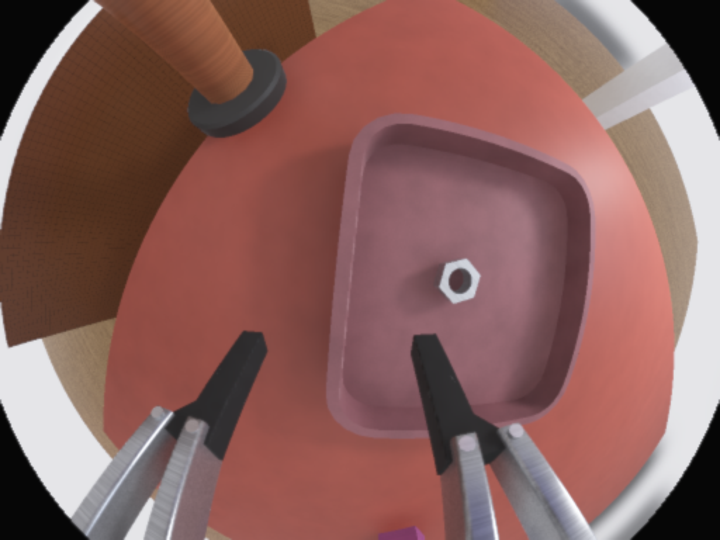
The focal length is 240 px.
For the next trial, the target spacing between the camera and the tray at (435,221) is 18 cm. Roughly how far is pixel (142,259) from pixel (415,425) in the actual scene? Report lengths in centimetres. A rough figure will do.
My estimate is 27 cm.
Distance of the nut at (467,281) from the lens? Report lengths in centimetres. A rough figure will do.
Maybe 15 cm.
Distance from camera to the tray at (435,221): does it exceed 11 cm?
yep
